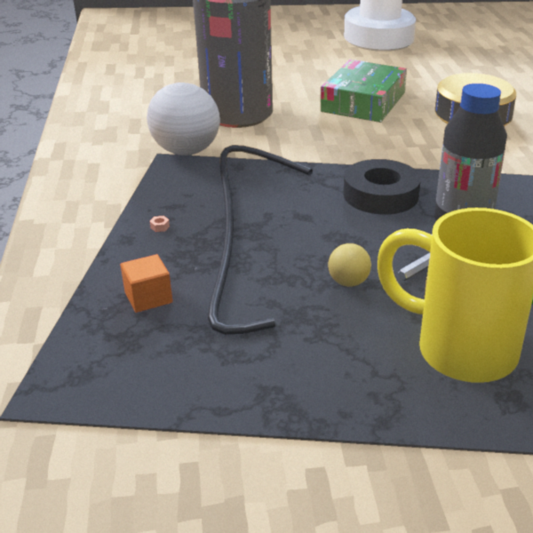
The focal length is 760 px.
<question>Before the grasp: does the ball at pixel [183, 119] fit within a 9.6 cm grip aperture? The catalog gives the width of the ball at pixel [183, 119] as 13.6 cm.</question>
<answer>no</answer>
